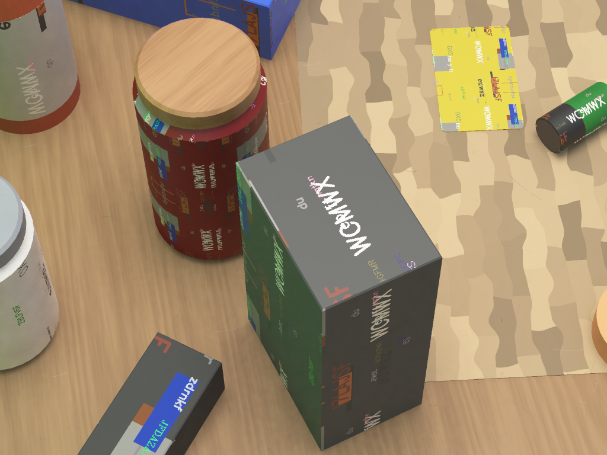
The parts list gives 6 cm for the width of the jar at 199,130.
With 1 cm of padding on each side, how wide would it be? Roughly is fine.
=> 8 cm
